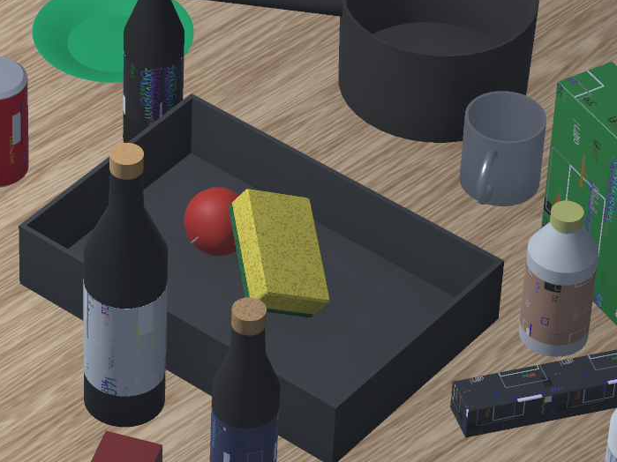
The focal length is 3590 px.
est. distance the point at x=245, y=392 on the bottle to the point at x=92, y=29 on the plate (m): 0.72
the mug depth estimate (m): 3.5
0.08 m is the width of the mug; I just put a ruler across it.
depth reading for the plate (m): 3.84
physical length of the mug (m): 0.12
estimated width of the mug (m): 0.08
